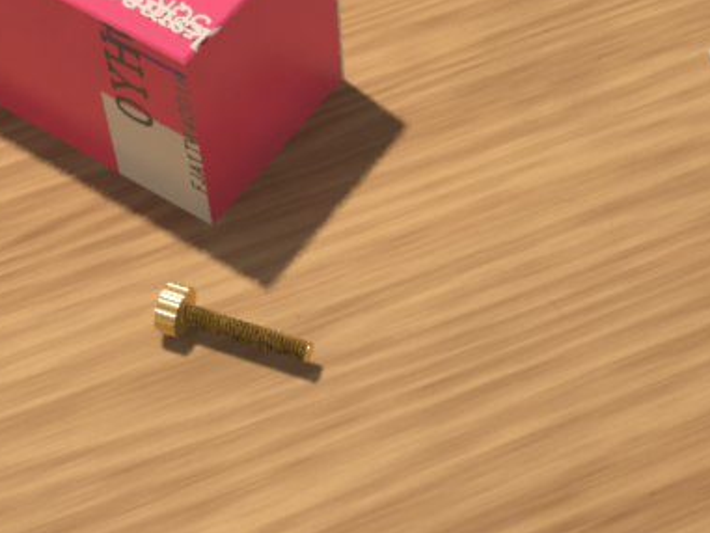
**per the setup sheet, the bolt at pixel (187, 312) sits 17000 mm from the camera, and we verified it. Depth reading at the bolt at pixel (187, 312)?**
17000 mm can't be right. It looks like about 502 mm.

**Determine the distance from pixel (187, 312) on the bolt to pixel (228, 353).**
16 mm.

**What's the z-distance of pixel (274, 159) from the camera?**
543 mm.

